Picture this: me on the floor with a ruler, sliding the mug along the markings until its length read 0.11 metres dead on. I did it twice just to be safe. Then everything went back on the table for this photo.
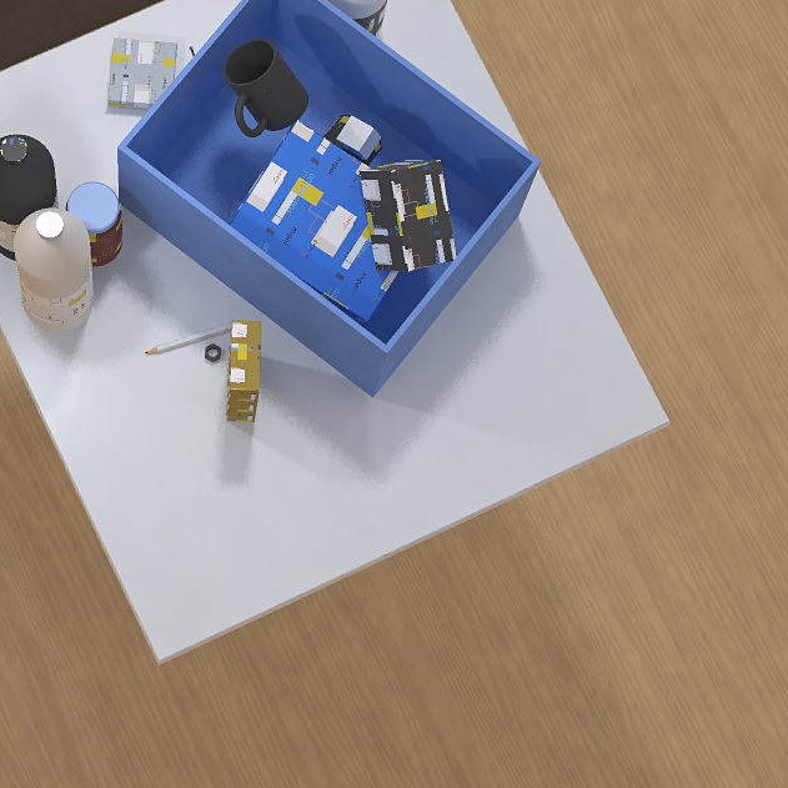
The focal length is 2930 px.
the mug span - 0.11 metres
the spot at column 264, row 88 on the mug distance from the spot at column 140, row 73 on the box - 0.26 metres
